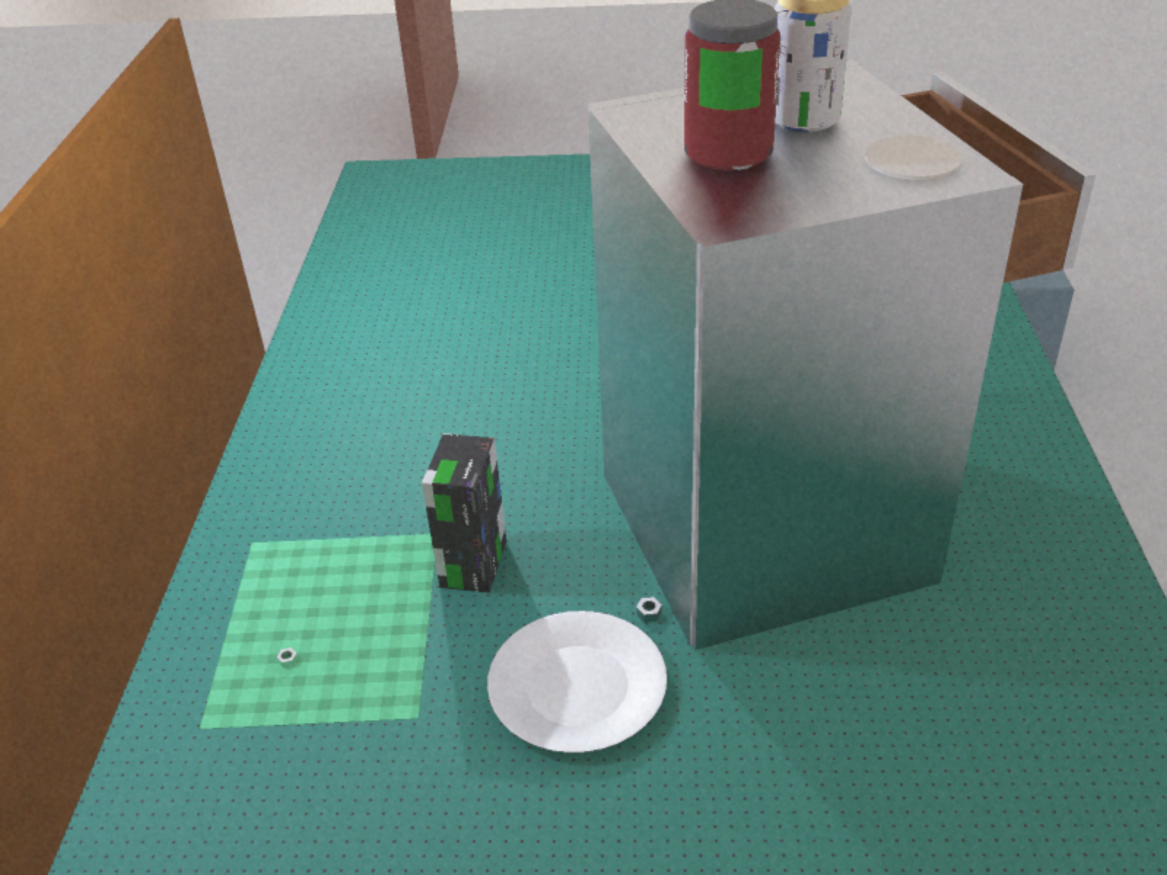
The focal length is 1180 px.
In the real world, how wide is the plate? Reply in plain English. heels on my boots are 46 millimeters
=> Probably around 195 millimeters.
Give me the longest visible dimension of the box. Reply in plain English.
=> Somewhere around 190 millimeters.
